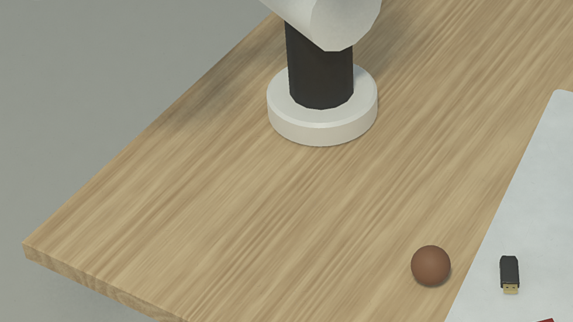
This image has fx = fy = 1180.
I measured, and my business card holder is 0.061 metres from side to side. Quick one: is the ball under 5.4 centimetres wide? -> yes
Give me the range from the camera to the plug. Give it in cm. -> about 116.9 centimetres
